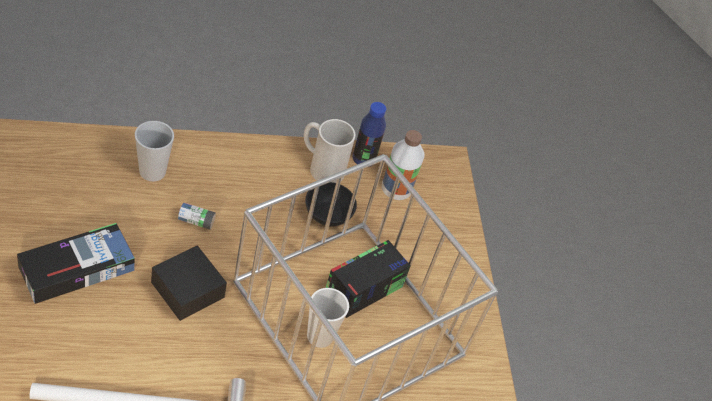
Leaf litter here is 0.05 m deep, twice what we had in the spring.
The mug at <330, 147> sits 1.96 m from the camera.
